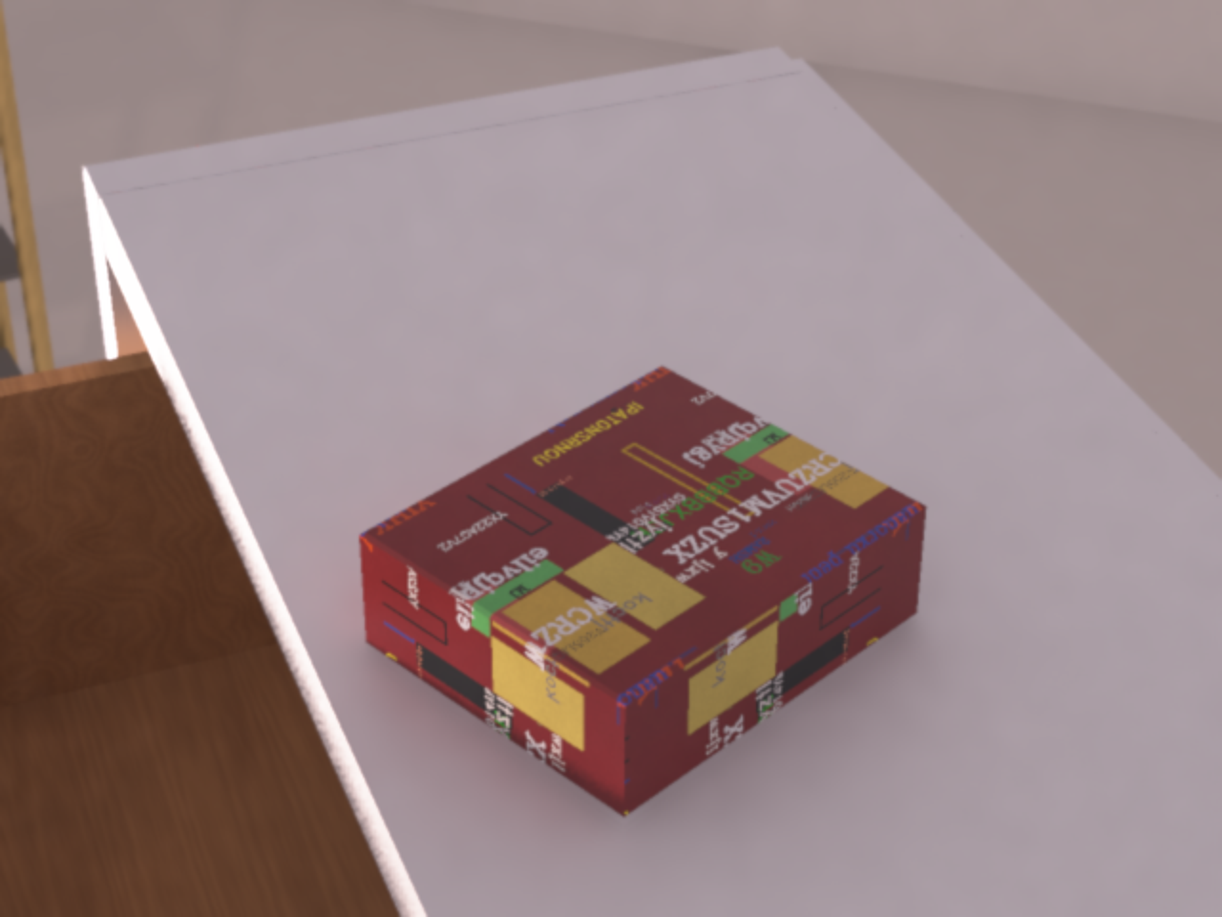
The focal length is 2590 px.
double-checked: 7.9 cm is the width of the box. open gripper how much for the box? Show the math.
True size = 7.9 cm (from the question)
There's nothing to calculate: the width is 7.9 cm.
